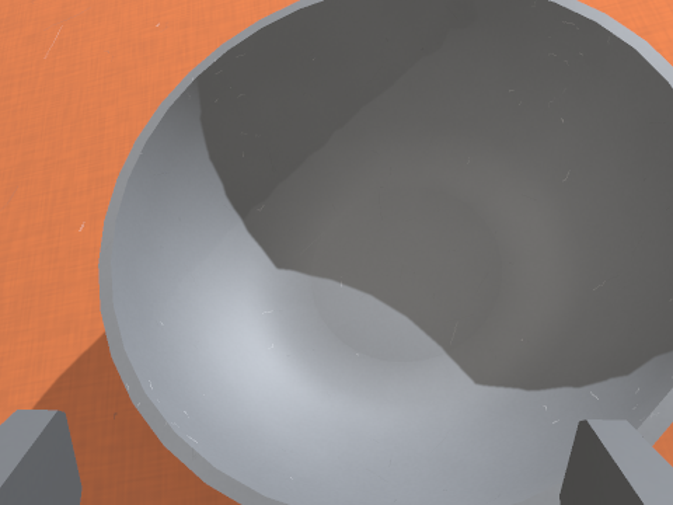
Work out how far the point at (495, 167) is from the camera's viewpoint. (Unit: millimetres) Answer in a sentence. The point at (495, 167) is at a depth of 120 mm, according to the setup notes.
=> The point at (495, 167) has a depth from the camera of 120 mm.
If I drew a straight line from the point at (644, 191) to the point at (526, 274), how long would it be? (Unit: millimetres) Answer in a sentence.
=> The 3D distance between the point at (644, 191) and the point at (526, 274) comes to 25 mm.
